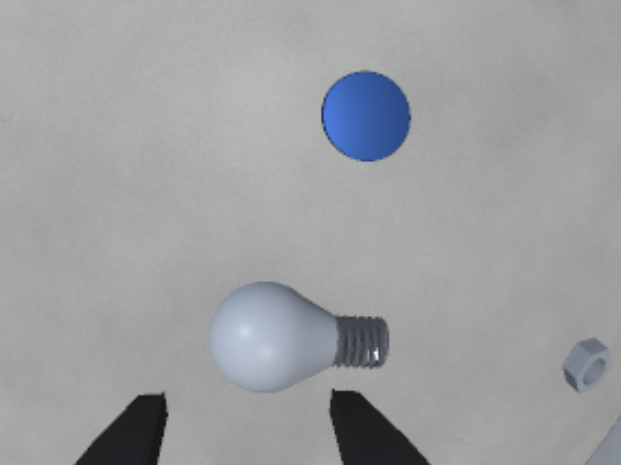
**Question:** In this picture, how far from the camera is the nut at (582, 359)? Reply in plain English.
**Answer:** The nut at (582, 359) sits about 11.6cm away.

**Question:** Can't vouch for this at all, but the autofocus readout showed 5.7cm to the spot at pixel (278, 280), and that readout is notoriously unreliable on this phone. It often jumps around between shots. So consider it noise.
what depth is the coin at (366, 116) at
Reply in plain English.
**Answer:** Approximately 8.9cm.

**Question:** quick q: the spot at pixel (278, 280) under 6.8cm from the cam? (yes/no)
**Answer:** No.

